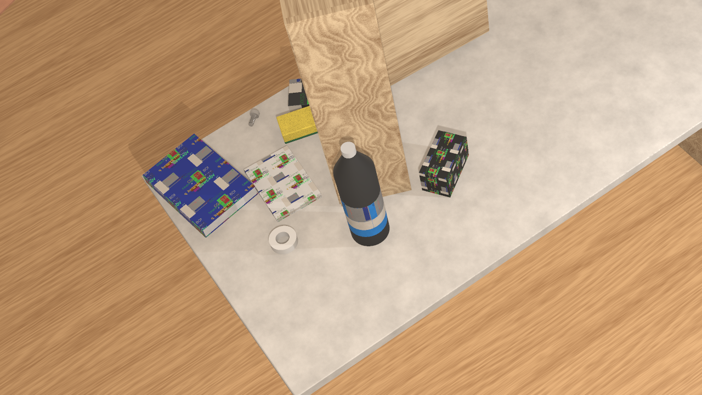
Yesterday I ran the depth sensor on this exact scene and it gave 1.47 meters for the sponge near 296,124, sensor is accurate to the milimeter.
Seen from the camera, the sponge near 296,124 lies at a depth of 1.47 meters.
